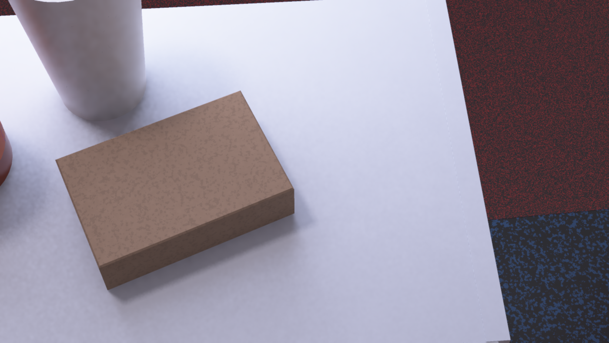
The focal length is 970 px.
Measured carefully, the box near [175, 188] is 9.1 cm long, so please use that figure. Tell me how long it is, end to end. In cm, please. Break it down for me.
Real span = 9.1 cm, as given
No estimate is needed, so the answer is 9.1 cm.
